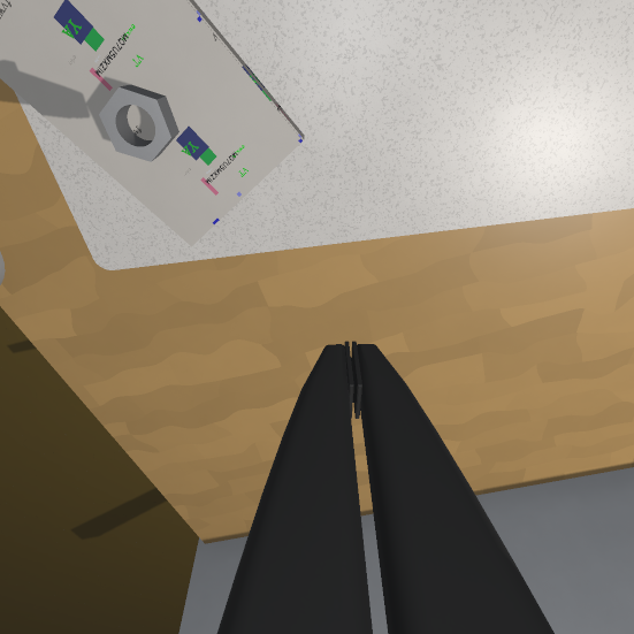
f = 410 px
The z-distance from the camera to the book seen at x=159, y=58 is 255 mm.
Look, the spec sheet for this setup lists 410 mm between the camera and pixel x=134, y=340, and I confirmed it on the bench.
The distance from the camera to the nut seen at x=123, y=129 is 273 mm.
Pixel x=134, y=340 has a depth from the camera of 410 mm.
